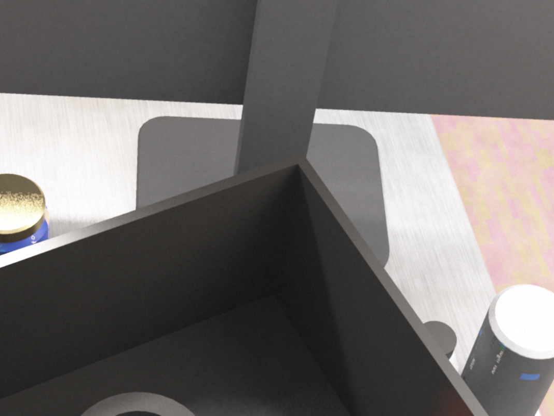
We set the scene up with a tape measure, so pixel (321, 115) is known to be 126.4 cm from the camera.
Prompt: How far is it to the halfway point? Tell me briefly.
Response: That would be 63.2 cm.

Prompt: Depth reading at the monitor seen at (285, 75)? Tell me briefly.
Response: 103.1 cm from the camera.

